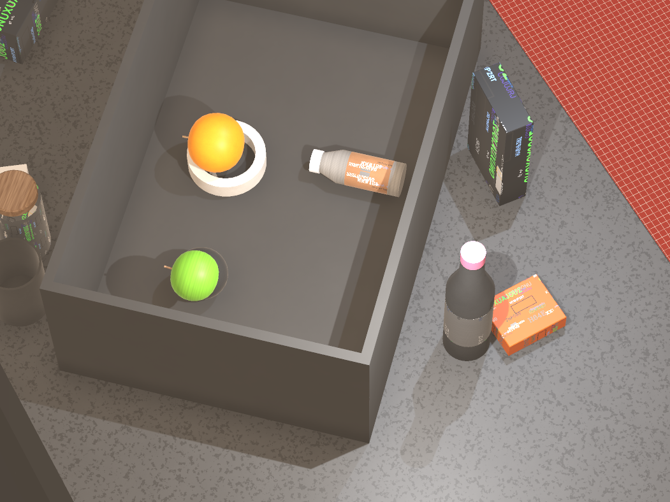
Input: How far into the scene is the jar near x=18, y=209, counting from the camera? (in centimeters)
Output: 307cm
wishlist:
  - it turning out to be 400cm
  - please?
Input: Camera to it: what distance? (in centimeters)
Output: 307cm
